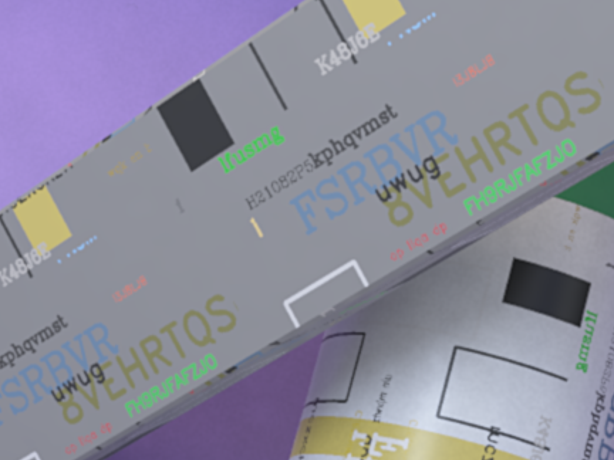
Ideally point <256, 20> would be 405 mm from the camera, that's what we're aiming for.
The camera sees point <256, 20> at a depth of 509 mm.
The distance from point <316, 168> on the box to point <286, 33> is 22 mm.
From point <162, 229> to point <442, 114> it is 58 mm.
